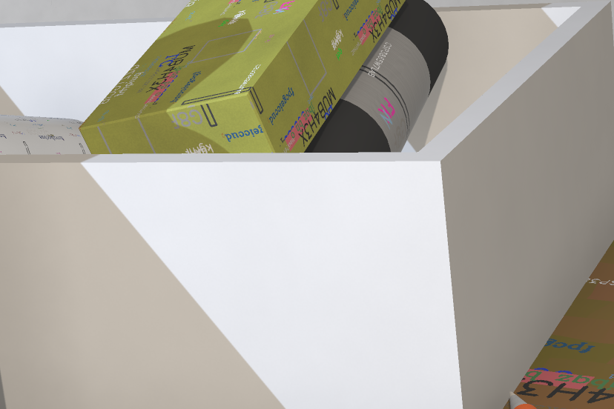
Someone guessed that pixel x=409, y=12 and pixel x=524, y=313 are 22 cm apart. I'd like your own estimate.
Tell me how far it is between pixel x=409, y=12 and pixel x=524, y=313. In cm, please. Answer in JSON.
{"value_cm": 19.9}
